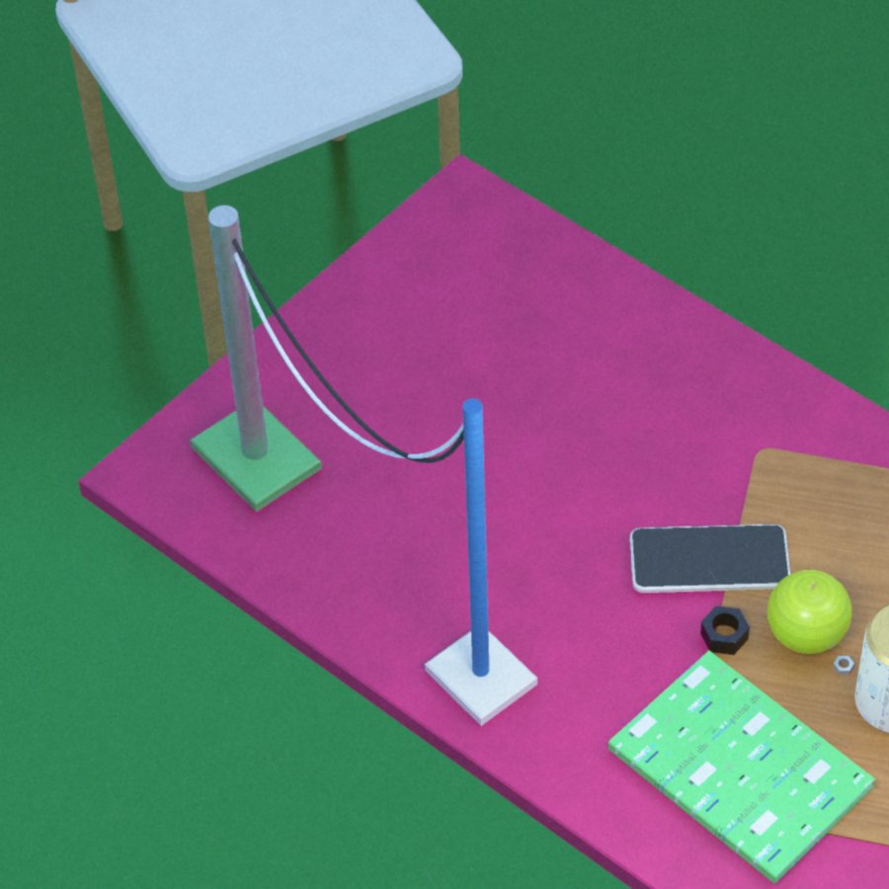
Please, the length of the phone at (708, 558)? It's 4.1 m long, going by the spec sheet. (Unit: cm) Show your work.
4.1 m can't be right, so I'll go by the picture.
Distance ≈ 251.1 cm
Edge pixels: (631, 560), (787, 556)
Apparent size = √((787 − 631)² + (560 − 556)²) = 156 px
Focal length ≈ 2680 px
True size = distance × apparent size ÷ focal length = 251.1 × 156 ÷ 2680 = 14.6 cm
